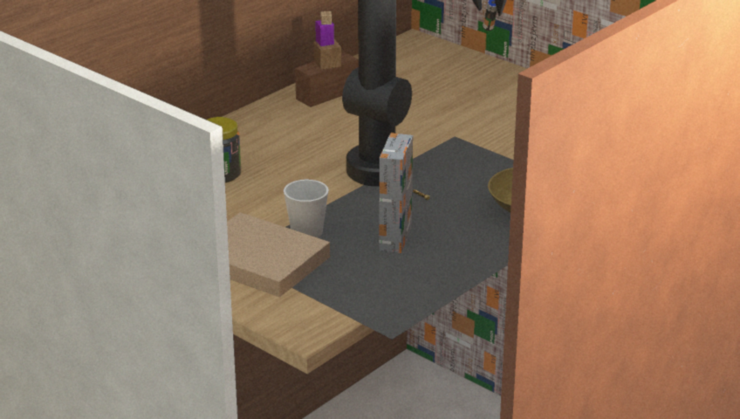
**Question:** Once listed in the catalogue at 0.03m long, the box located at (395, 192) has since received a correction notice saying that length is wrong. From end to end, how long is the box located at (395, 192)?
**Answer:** ~0.19m

